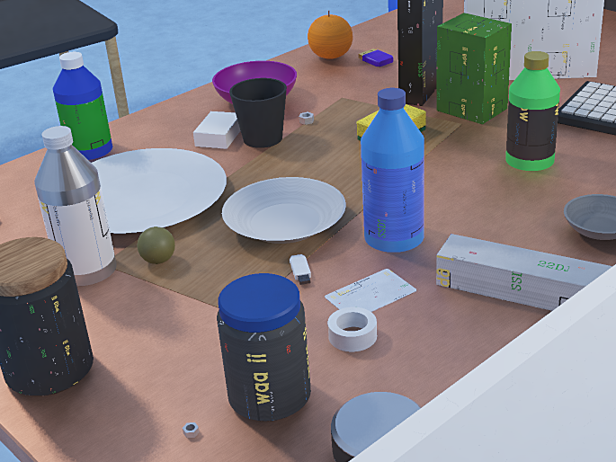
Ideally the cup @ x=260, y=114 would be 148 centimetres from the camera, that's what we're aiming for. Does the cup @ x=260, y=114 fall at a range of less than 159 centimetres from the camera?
yes
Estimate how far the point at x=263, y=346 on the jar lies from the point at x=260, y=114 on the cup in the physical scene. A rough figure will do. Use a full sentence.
The direct distance between the point at x=260, y=114 on the cup and the point at x=263, y=346 on the jar works out to 55 centimetres.
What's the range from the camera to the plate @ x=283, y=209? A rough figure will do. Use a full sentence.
The depth at the plate @ x=283, y=209 is 121 centimetres.
